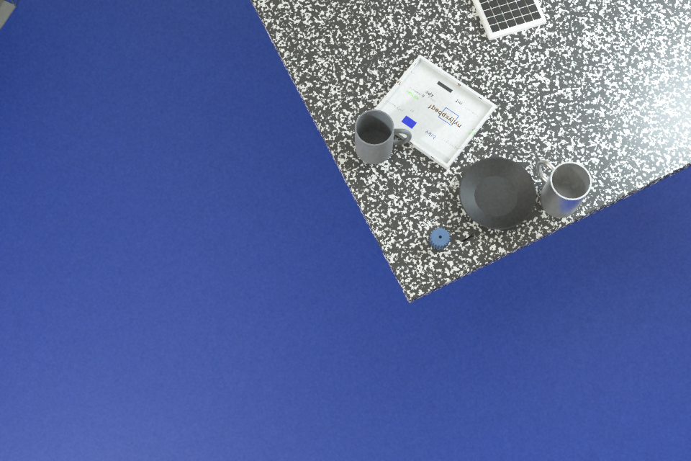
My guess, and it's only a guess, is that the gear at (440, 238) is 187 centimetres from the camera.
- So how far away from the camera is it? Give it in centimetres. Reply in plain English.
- The camera is separated from the gear at (440, 238) by 169 centimetres.
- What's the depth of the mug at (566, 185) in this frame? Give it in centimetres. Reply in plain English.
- In camera coordinates, the mug at (566, 185) has a depth of 174 centimetres.
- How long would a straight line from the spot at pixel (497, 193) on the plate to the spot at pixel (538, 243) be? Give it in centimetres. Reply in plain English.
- Between the spot at pixel (497, 193) on the plate and the spot at pixel (538, 243), the distance is 96 centimetres.
